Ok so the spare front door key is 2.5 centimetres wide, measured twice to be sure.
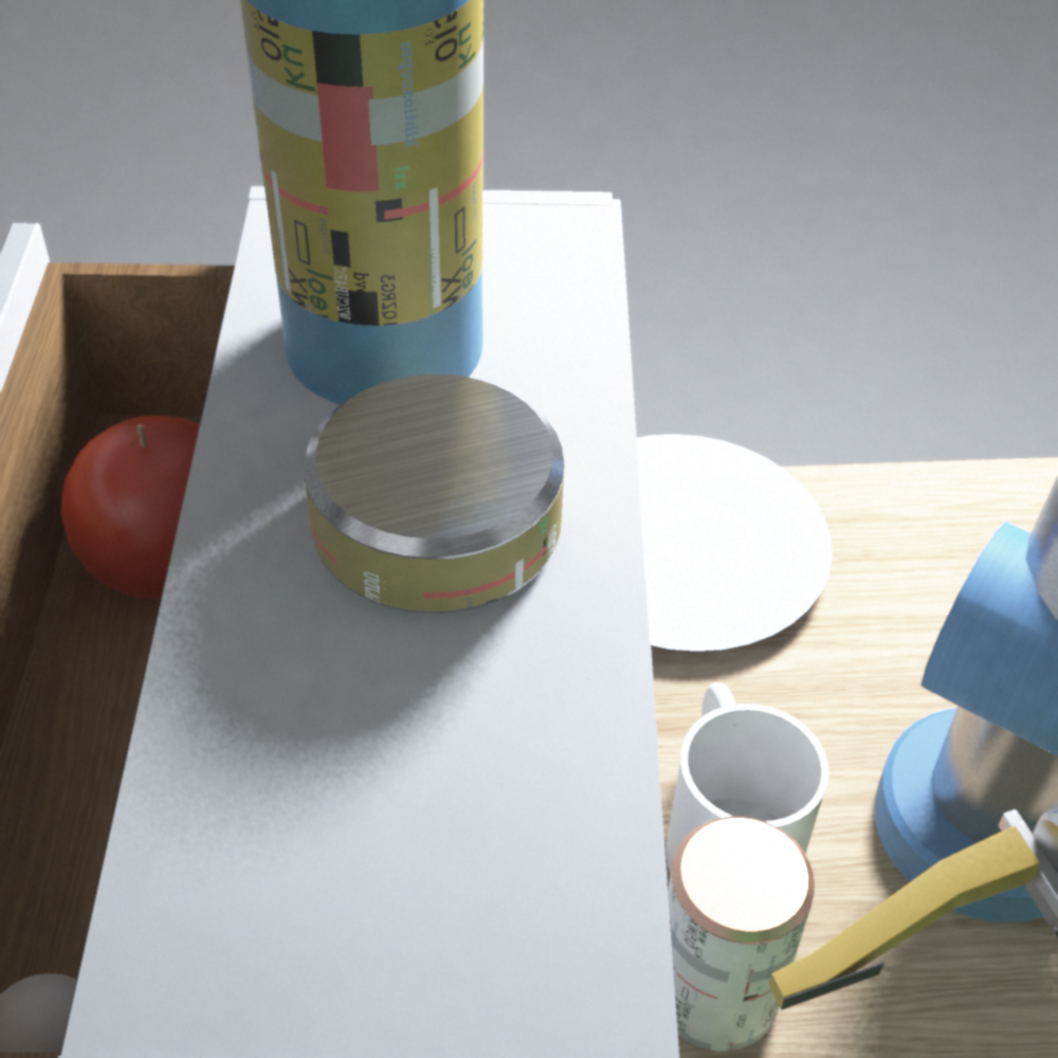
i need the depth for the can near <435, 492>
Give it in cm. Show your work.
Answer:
True size ≈ 8.1 cm
Edge pixels: (307, 493), (562, 493)
Apparent size = 562 - 307 = 255 px
Focal length ≈ 1500 px
Depth = focal length · true size / apparent size = 1500 · 8.1 / 255 = 47.6 cm
